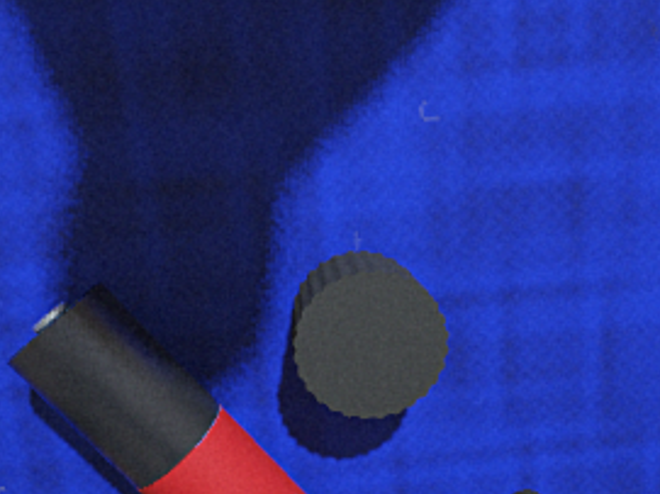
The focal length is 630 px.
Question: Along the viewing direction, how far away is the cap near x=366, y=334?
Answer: 9.3 cm.

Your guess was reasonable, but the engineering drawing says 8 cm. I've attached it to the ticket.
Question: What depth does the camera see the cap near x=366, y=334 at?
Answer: 8 cm.

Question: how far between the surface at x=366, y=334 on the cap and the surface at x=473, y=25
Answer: 4.5 cm.

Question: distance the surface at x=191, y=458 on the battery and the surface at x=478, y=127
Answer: 6 cm.

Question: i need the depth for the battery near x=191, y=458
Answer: 8 cm.

